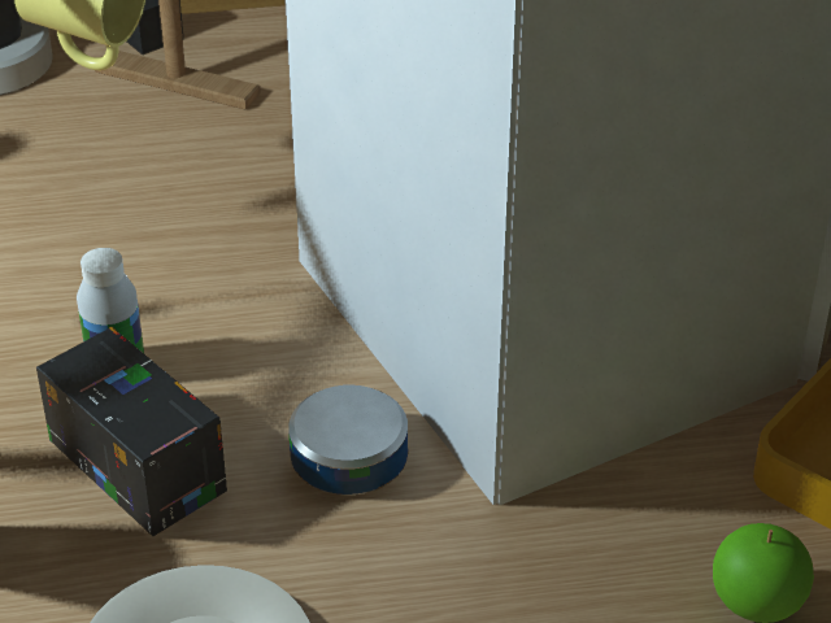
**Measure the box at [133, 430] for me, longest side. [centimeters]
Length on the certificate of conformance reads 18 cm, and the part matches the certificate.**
18 cm.

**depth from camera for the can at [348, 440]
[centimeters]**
148 cm.

